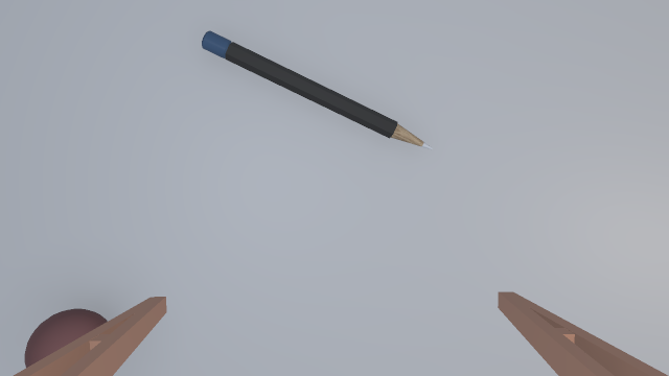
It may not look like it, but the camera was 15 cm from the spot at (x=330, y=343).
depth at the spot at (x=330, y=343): 15 cm.
